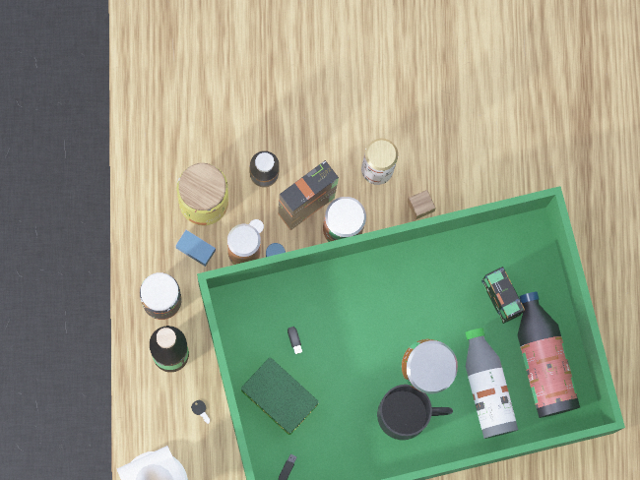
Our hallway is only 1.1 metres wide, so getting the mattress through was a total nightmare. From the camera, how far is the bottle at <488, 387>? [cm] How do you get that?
Real size ≈ 5.5 cm
Opposite edges: (471, 386), (504, 377)
Size in the image = sqrt((504 - 471)^2 + (386 - 377)^2) = 34 px
Focal length ≈ 2380 px
Distance from the camera = focal length * real size / size in the image = 2380 * 5.5 / 34 = 385.0 cm
